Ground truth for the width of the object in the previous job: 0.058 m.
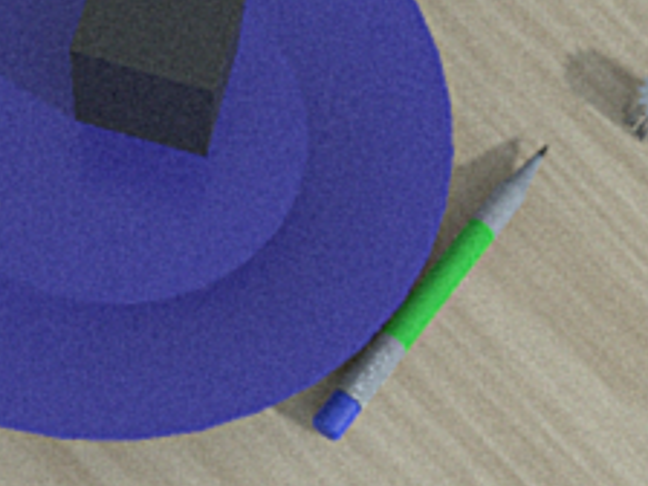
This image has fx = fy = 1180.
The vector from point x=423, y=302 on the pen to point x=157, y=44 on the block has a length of 0.112 m.
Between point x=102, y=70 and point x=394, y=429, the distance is 0.138 m.
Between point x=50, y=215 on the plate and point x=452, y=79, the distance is 0.146 m.
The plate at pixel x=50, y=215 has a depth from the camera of 0.372 m.
